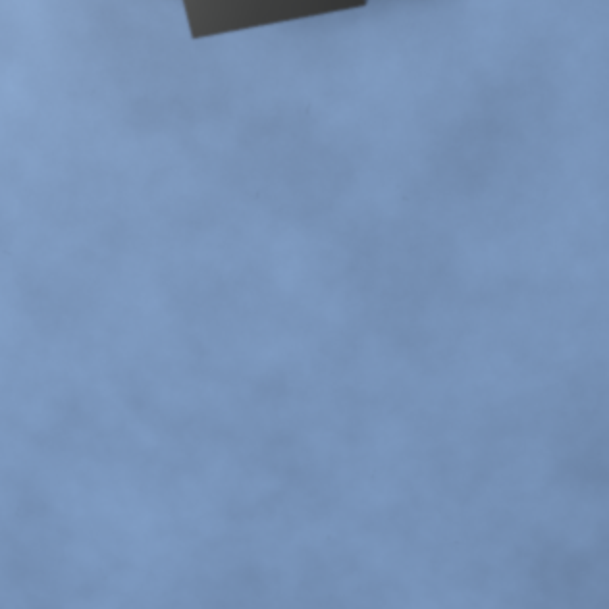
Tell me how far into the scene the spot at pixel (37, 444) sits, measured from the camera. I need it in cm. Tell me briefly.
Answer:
45.8 cm.
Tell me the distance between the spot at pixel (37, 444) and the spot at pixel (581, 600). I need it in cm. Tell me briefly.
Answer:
Roughly 25.2 cm in a straight line.
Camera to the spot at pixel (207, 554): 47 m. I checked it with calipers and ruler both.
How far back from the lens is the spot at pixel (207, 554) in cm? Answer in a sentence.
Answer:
I think there's been a mix-up: it looks like 47.3 cm, not 47 m.
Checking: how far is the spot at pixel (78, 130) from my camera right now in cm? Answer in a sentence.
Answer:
I'd say 39.8 cm.
